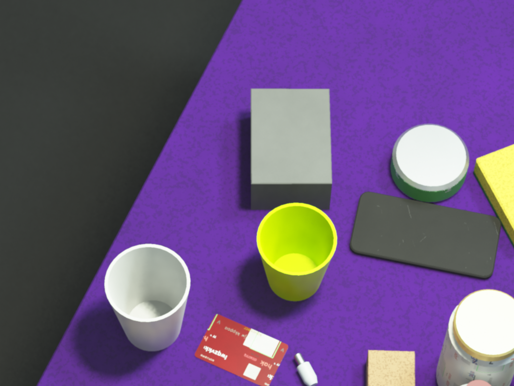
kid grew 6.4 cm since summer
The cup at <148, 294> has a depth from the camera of 178 cm.
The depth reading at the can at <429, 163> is 184 cm.
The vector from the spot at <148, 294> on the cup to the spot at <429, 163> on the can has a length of 34 cm.
